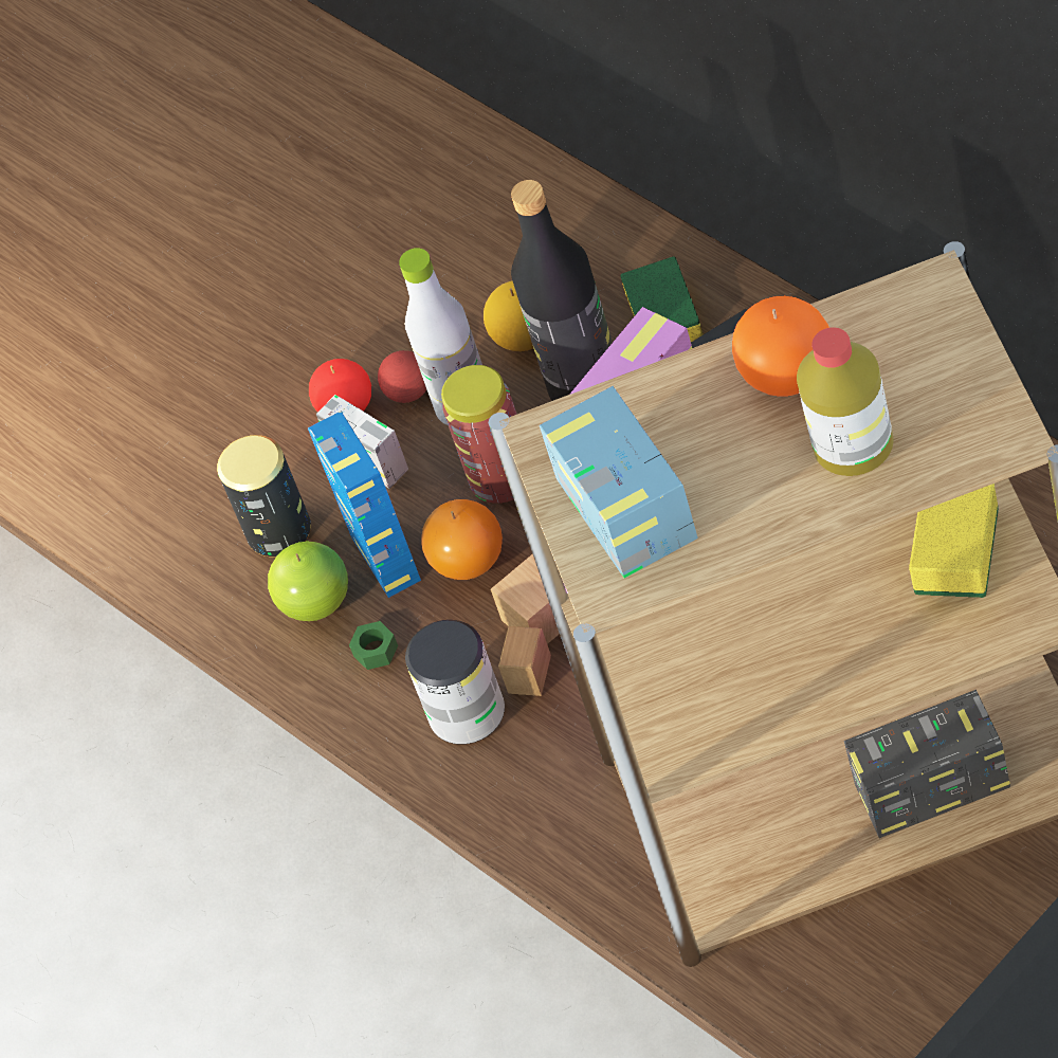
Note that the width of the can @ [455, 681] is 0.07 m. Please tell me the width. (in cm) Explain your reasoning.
True size = 7.0 cm (as stated)
Answer: 7.0 cm
